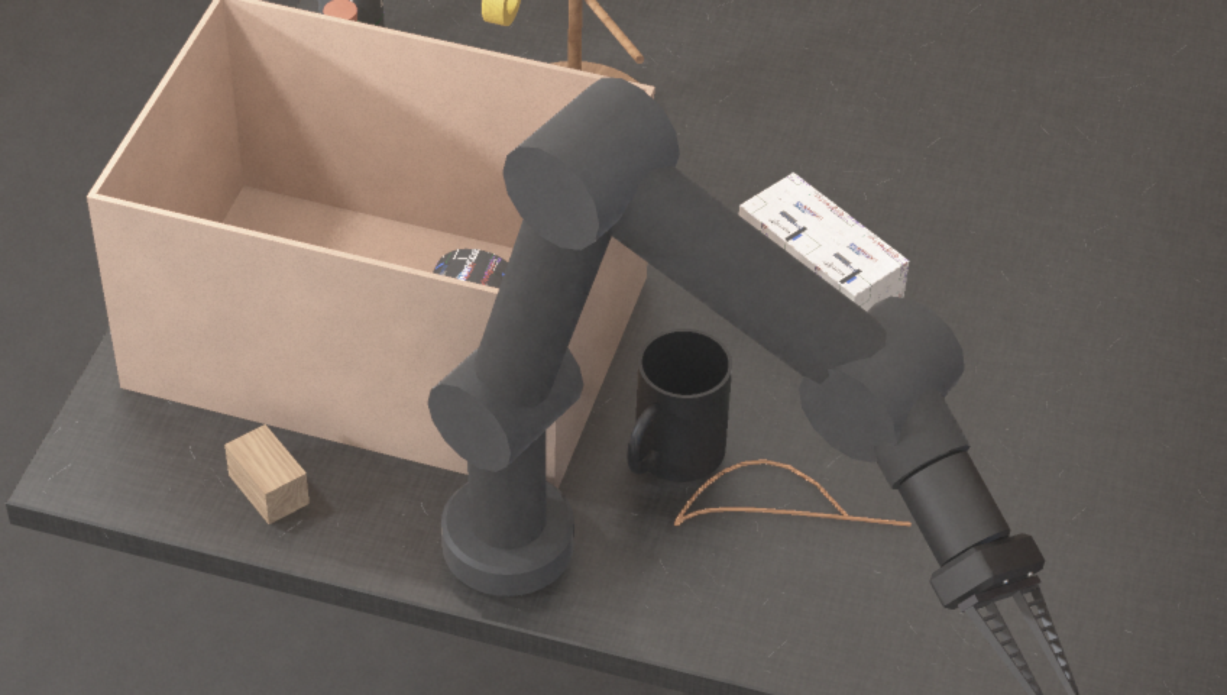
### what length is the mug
0.4 ft

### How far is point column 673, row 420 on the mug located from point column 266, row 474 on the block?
1.1 ft

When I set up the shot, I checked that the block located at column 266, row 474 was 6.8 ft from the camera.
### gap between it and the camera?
6.8 ft

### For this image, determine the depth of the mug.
6.8 ft

